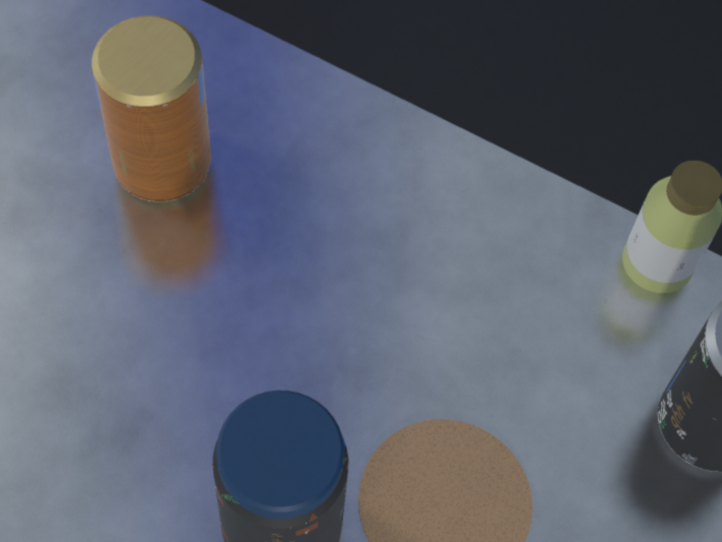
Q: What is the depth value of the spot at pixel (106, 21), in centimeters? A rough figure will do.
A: 100
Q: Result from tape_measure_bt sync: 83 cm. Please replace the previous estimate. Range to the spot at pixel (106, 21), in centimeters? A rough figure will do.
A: 83
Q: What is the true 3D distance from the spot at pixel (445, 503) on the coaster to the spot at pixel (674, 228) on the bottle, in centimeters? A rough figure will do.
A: 18
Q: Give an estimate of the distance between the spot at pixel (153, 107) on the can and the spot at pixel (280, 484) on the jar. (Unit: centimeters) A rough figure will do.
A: 21
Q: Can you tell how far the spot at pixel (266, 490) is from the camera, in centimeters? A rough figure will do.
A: 59
